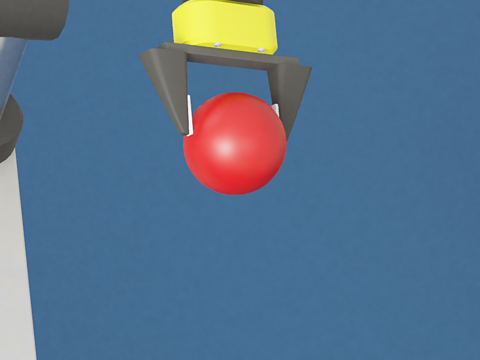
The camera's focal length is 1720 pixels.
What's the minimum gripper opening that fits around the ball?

61 mm

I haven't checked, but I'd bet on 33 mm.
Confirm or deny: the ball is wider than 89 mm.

no

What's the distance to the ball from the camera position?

1081 mm

